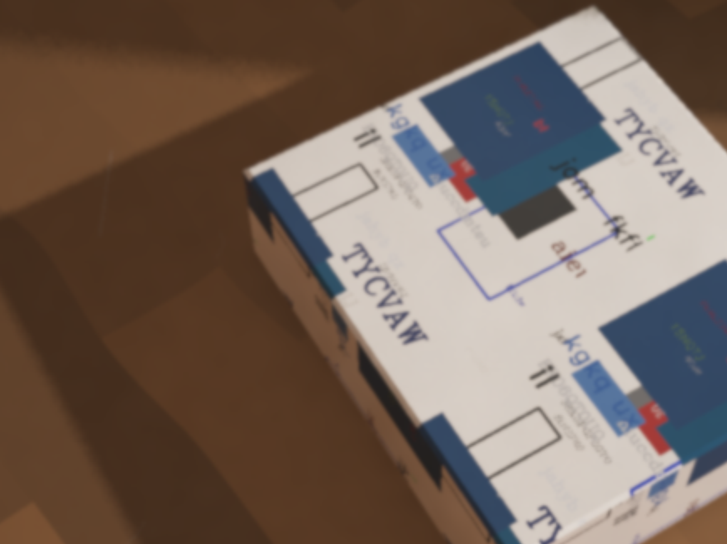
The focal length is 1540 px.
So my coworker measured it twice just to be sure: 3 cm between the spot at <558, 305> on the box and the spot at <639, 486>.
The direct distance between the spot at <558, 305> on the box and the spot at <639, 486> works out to 3 cm.
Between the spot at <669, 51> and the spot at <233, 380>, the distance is 10 cm.
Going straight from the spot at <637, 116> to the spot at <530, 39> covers 2 cm.
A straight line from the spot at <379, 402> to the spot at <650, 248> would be 5 cm long.
